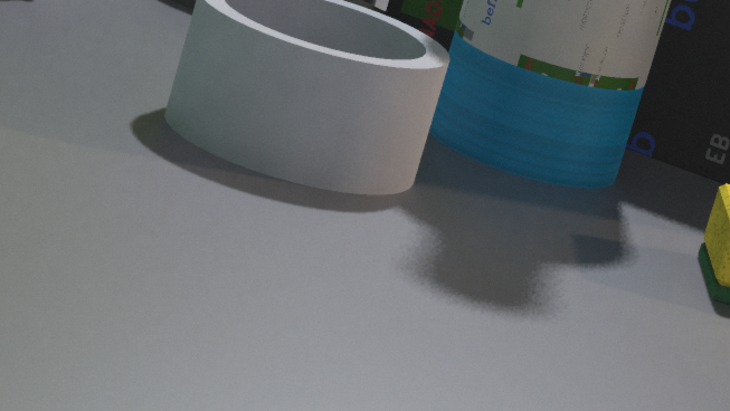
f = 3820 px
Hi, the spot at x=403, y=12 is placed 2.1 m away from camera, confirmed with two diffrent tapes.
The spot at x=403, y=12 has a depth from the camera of 2.1 m.
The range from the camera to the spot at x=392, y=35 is 1.9 m.
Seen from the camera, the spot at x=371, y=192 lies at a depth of 1.8 m.
